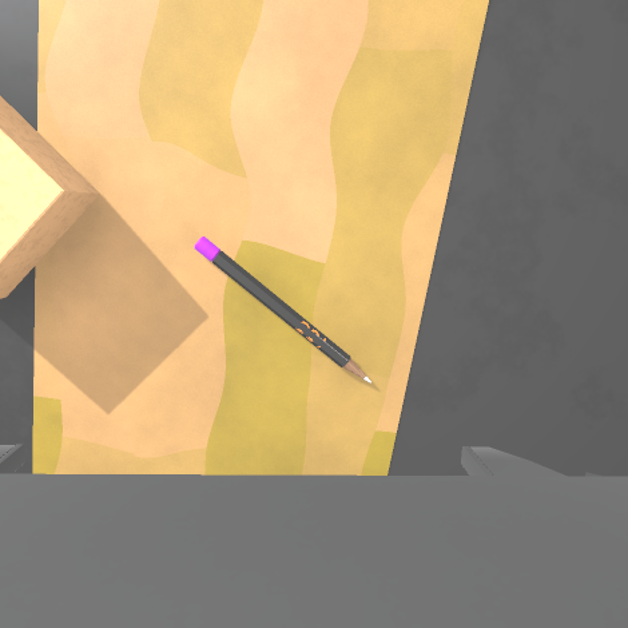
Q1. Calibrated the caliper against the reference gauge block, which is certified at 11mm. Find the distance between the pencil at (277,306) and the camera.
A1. Roughly 290mm.

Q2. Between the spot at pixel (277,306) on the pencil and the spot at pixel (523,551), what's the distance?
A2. The distance is about 254mm.

